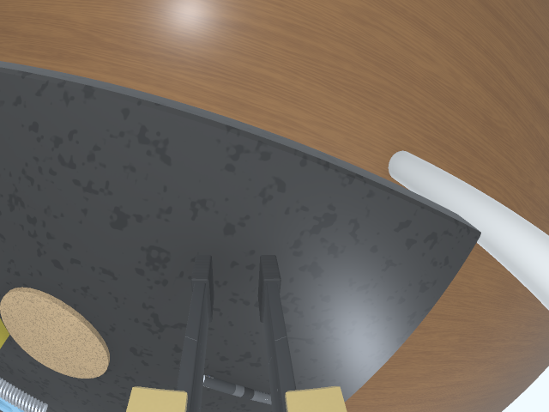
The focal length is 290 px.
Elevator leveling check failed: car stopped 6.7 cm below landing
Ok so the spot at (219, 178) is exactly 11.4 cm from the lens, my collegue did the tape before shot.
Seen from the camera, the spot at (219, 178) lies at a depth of 11.4 cm.
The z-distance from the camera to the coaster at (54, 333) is 13.6 cm.
